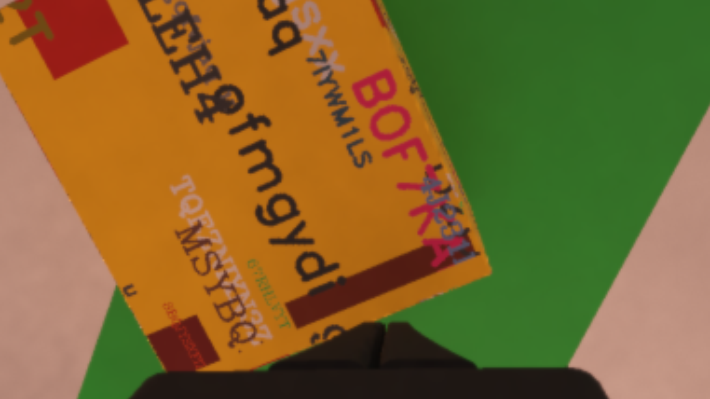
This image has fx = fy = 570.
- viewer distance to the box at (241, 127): 0.16 meters.
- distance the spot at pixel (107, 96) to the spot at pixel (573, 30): 0.18 meters.
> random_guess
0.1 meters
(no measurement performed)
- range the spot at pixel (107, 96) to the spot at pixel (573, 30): 0.18 meters.
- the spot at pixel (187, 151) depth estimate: 0.16 meters.
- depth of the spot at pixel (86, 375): 0.3 meters.
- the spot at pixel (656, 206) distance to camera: 0.24 meters.
